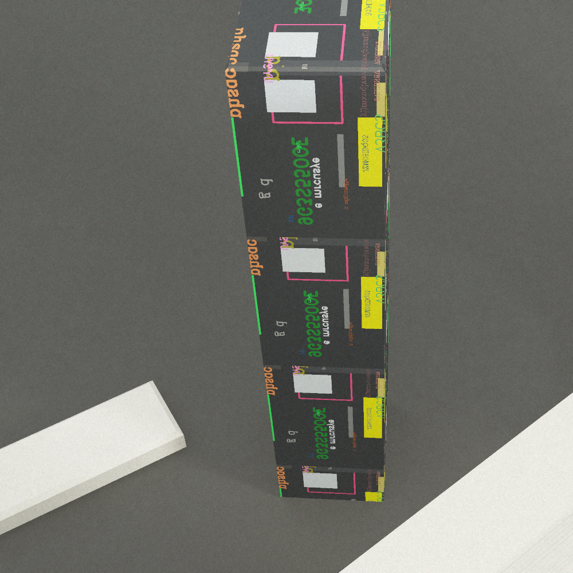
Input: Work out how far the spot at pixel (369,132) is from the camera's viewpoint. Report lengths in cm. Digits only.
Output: 27
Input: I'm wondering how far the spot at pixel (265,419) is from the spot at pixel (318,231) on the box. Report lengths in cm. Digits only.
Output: 15
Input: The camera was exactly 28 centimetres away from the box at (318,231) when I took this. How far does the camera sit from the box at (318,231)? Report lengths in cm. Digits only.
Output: 28
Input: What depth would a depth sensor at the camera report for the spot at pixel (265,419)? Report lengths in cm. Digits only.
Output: 40
